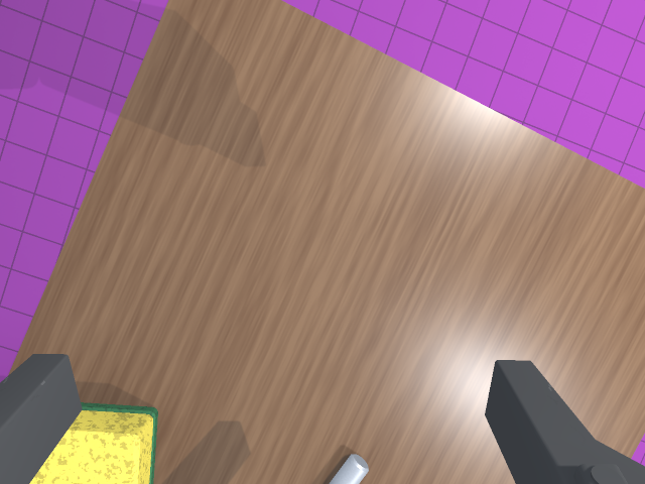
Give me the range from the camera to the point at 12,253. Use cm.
19.6
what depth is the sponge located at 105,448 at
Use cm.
17.9
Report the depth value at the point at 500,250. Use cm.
20.9
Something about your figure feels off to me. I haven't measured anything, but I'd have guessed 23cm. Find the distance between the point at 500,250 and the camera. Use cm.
20.9
